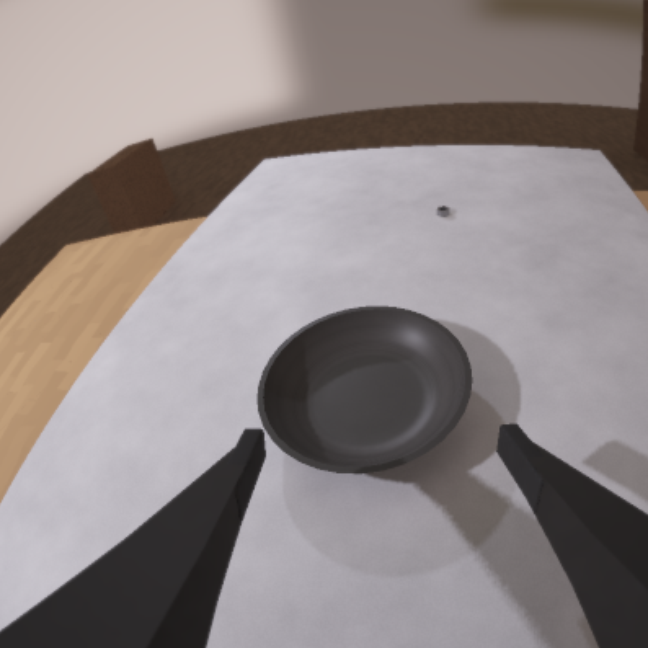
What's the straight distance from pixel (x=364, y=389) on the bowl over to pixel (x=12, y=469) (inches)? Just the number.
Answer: 9
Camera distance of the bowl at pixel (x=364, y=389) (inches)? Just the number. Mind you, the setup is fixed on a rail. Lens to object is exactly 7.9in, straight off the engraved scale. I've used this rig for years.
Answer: 7.9
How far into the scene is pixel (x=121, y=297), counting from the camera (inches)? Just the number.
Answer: 13
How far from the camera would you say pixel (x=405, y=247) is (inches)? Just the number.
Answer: 11.6
